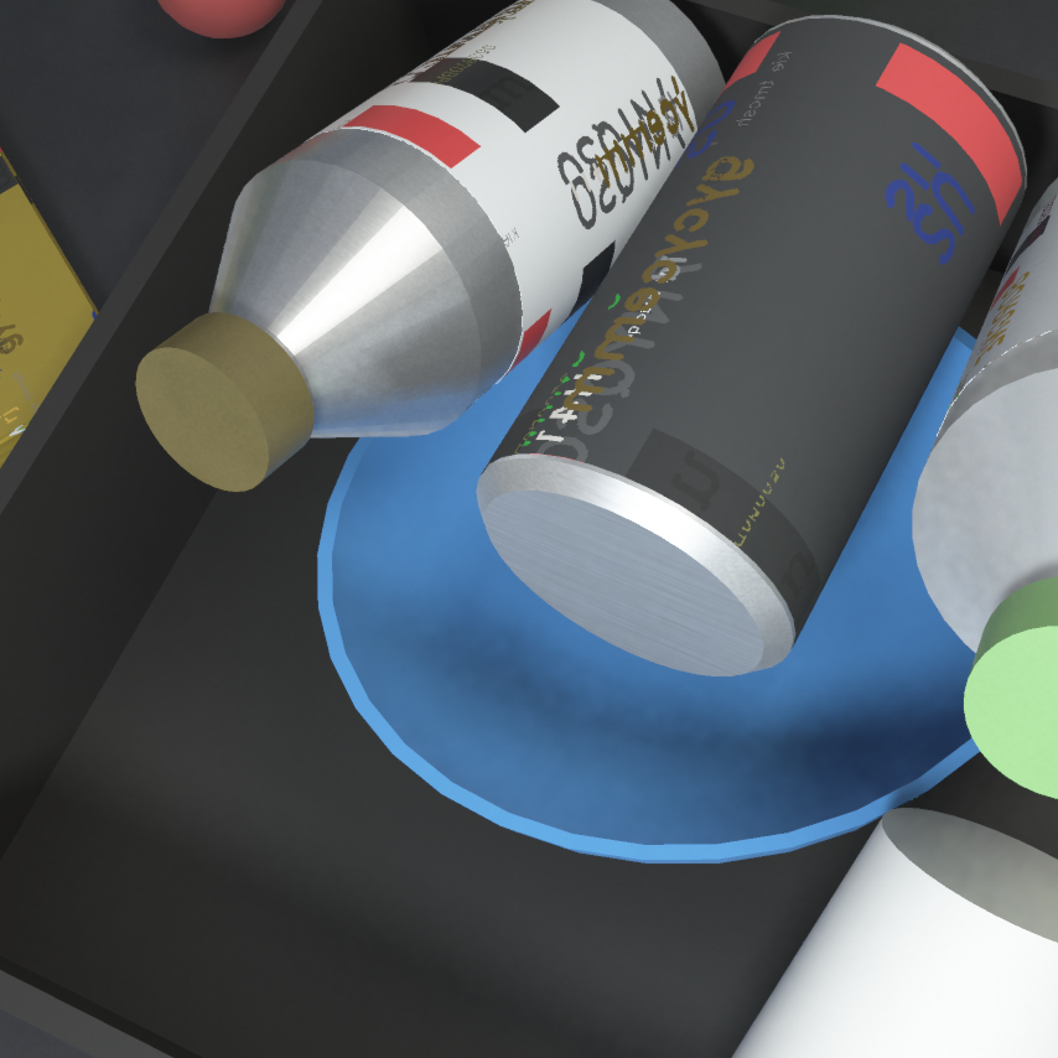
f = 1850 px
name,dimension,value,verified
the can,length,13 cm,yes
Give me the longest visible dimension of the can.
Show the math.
Real span ~ 13.0 cm (as stated)
Answer: 13.0 cm
